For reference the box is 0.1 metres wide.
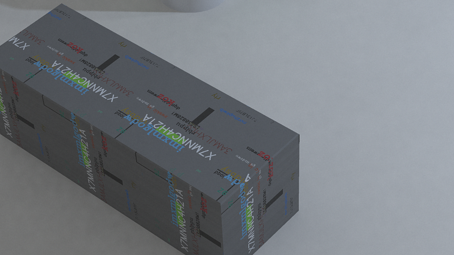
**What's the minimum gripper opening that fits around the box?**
0.1 metres

